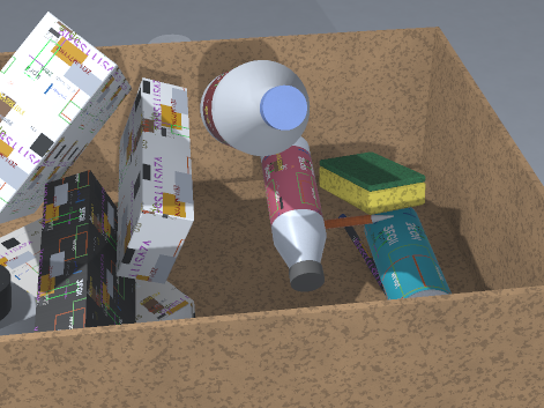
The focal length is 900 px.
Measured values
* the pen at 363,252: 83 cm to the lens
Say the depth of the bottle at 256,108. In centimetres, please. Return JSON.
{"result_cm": 60.5}
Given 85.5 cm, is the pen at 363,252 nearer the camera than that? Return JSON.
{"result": true}
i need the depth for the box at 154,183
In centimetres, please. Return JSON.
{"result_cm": 68.8}
